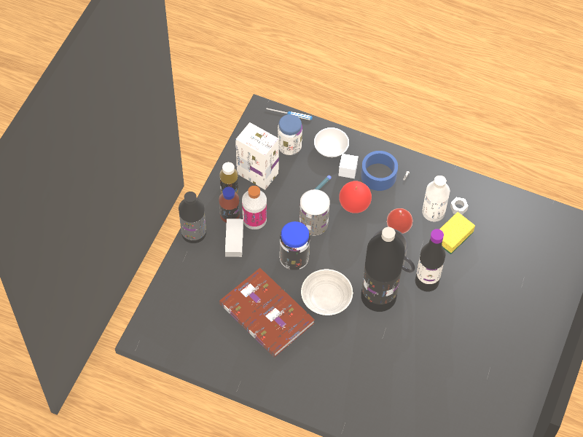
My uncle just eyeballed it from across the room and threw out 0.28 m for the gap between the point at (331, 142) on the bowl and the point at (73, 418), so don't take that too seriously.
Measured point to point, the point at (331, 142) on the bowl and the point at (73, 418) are 1.1 m apart.
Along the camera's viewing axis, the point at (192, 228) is 3.21 m out.
